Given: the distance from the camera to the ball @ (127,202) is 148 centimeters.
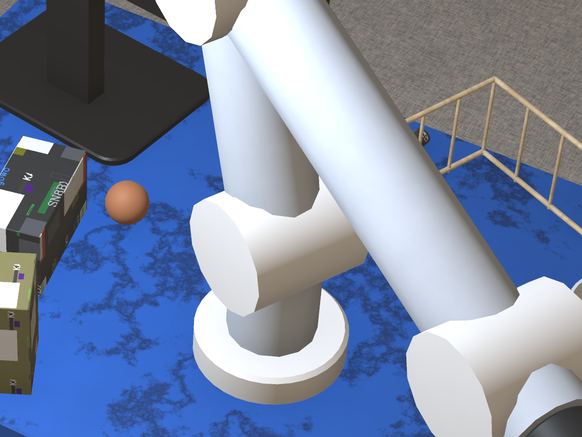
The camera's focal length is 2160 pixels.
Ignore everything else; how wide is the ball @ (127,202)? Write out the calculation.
Depth = 148.0 cm (from the question)
Endpoints: (105, 202), (149, 202)
Size in pixels = 149 − 105 = 44 px
True size = depth × size in pixels / focal length = 148.0 × 44 / 2160 = 3.0 cm
